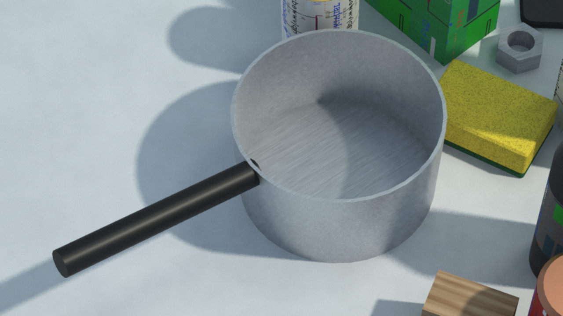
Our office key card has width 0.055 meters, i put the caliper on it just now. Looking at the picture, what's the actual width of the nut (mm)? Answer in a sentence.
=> That'd be about 38 millimetres.
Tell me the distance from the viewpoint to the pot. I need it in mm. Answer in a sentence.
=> The camera is 1164 millimetres from the pot.
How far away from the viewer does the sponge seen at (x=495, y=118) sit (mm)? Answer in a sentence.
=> The depth is 1139 millimetres.
